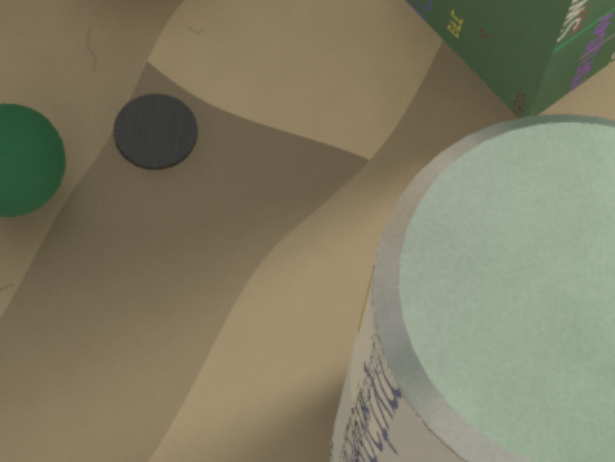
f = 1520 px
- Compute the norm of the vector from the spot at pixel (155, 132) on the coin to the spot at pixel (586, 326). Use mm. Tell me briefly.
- Roughly 165 millimeters in a straight line.
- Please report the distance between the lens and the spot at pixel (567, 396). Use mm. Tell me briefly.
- Approximately 255 millimeters.
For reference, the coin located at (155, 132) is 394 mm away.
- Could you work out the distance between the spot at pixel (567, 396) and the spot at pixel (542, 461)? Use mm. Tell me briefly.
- Straight line: 12 millimeters.
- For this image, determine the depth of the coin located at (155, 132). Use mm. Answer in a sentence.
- It's 394 millimeters.
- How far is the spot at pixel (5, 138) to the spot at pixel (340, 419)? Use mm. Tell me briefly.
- 106 millimeters
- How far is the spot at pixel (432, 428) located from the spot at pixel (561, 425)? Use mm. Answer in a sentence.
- I get 21 millimeters.
